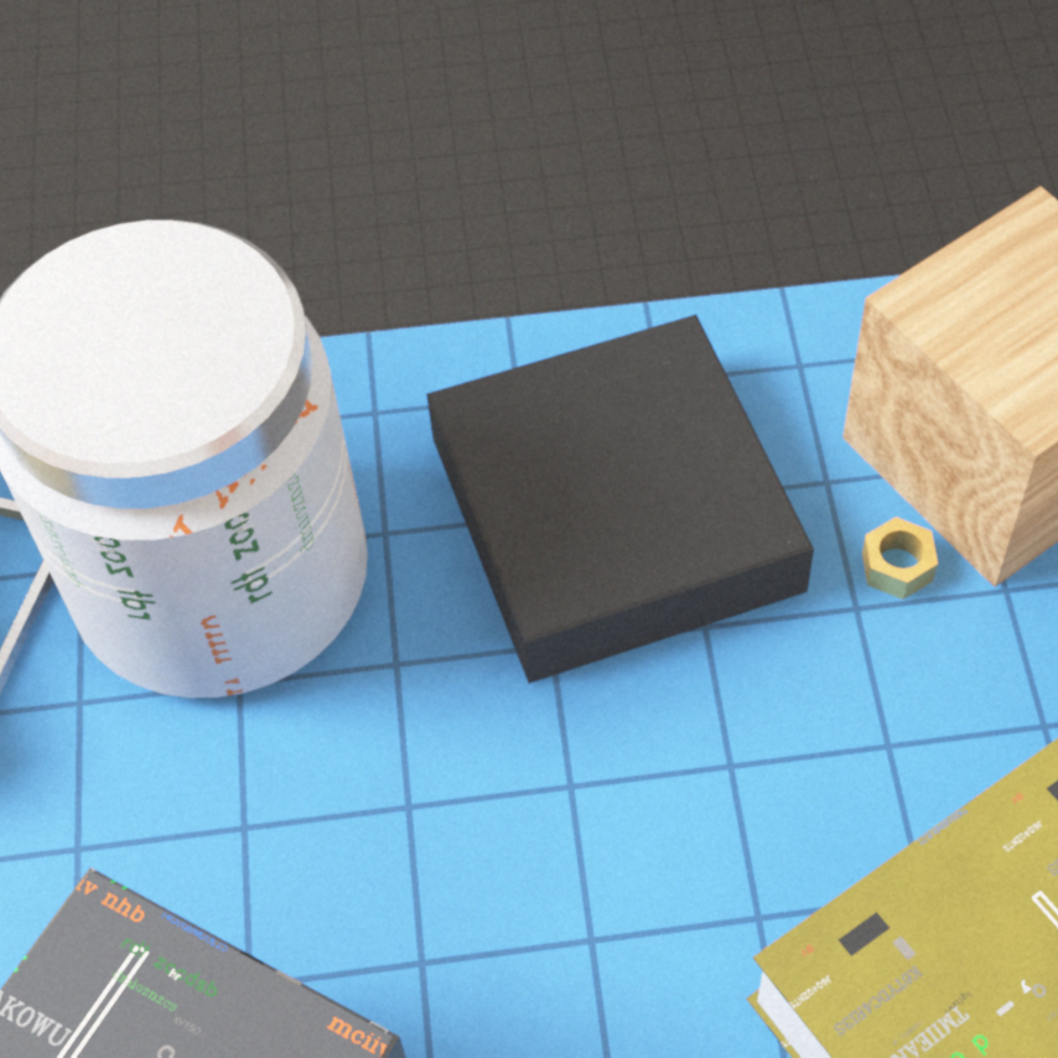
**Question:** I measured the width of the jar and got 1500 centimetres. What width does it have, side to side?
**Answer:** It looks closer to 6.9 centimetres, so I'd double-check that 1500 centimetres.

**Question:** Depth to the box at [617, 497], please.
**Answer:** 45.6 centimetres.

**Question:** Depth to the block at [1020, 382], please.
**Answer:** 43.1 centimetres.

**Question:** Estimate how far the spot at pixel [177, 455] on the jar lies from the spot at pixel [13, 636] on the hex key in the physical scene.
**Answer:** 10.7 centimetres.

